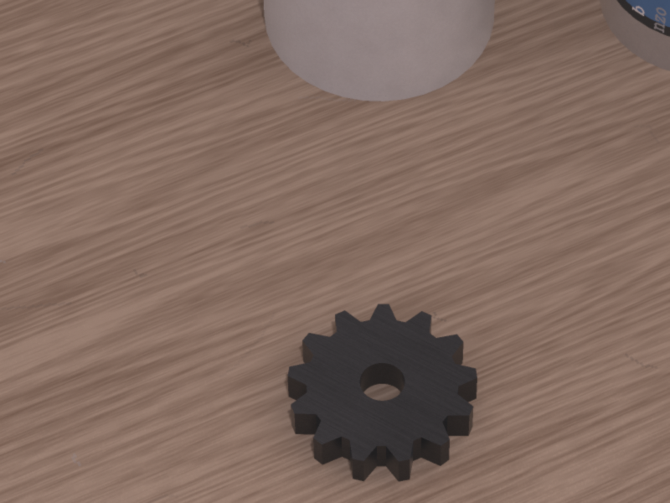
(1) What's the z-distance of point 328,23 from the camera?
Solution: 806 mm
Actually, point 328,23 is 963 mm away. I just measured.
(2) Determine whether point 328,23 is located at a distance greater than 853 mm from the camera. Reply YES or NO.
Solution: YES
